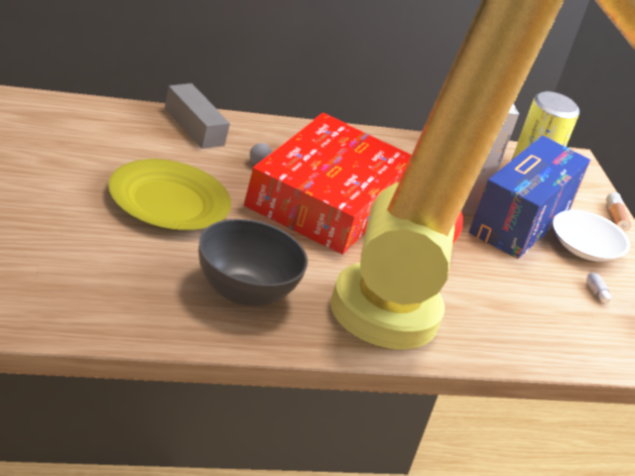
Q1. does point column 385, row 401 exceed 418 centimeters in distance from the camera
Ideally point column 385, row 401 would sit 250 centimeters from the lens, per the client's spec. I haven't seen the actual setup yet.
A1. nope

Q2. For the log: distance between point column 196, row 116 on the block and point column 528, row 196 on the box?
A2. The distance is about 45 centimeters.

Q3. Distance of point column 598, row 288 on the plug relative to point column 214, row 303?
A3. Approximately 52 centimeters.

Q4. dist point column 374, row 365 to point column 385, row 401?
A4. About 108 centimeters, straight-line.

